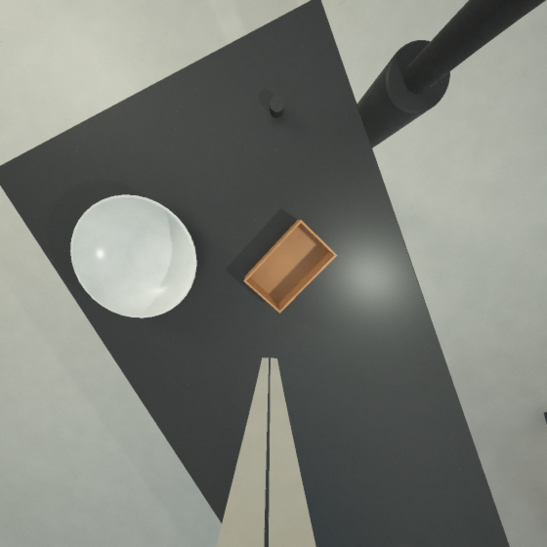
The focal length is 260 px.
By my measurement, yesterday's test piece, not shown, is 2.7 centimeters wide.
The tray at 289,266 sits 42.5 centimeters from the camera.
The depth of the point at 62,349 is 116.8 centimeters.
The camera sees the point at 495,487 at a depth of 136.9 centimeters.
